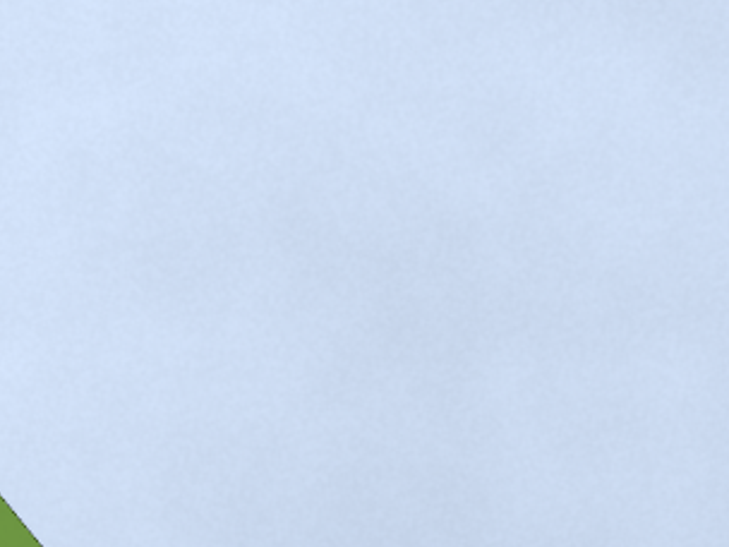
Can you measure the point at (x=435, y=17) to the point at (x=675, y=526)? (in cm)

7 cm.

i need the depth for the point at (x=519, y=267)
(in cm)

16 cm.

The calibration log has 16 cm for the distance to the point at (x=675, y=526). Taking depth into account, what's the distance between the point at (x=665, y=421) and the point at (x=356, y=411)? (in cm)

4 cm.

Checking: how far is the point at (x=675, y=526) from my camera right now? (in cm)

16 cm.

